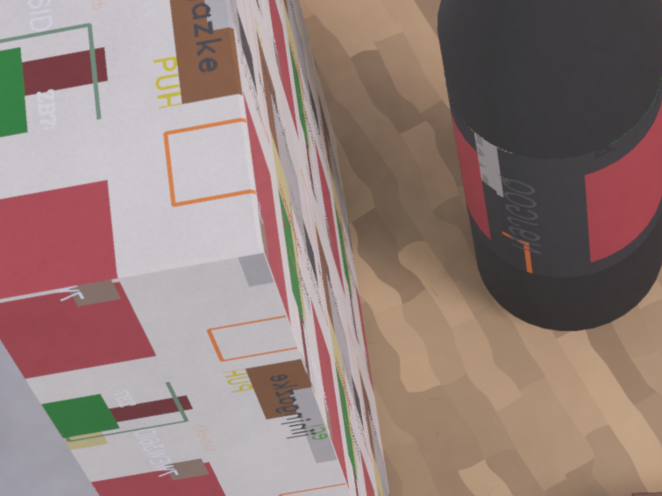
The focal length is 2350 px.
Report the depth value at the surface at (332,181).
approx. 28 in
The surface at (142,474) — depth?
approx. 20.3 in
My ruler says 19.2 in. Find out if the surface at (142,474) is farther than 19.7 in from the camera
no
